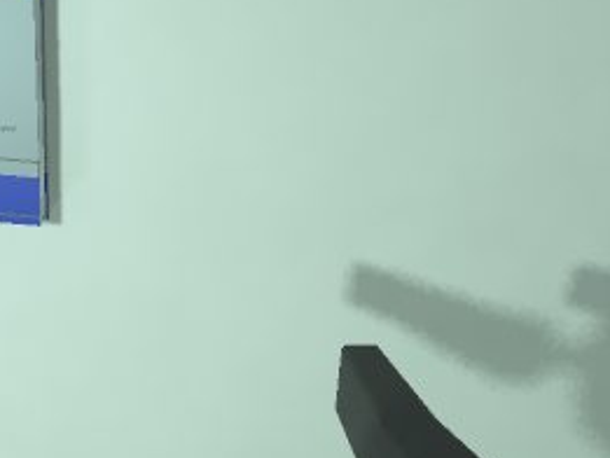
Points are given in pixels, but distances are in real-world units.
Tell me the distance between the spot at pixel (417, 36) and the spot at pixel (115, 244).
17 cm

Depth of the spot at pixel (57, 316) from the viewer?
30 cm

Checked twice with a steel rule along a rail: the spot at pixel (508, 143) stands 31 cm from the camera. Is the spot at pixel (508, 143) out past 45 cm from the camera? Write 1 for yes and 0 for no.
0

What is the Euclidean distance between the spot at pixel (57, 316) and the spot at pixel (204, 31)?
17 cm

